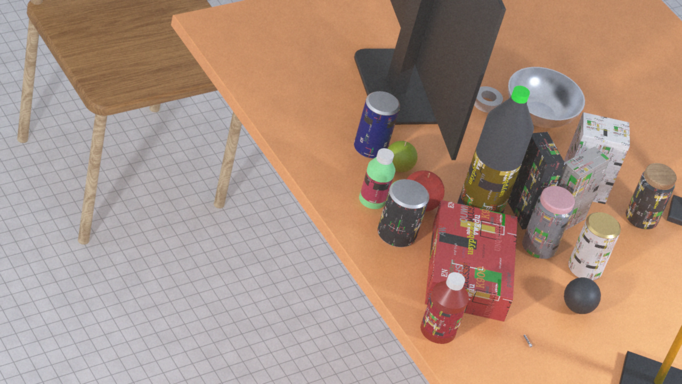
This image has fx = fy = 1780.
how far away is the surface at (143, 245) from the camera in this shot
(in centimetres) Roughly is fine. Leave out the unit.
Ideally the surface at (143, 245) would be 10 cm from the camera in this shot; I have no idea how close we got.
443
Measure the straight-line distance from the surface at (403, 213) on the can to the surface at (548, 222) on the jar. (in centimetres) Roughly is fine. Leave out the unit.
27
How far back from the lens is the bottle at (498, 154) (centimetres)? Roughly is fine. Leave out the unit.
321
